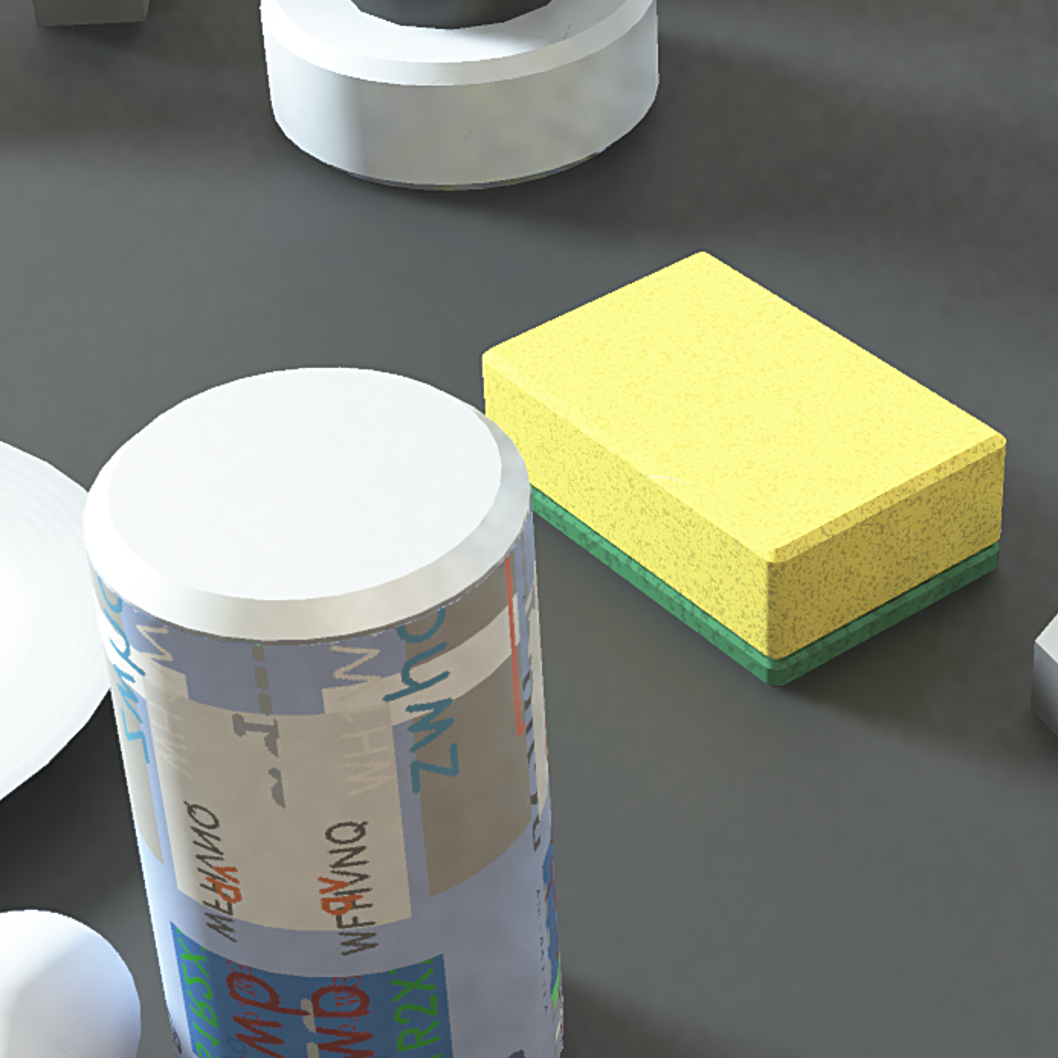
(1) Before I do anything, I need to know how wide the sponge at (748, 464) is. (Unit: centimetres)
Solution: 6.8 centimeters
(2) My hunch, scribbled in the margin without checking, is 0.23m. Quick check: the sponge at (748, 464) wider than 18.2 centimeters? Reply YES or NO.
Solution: NO
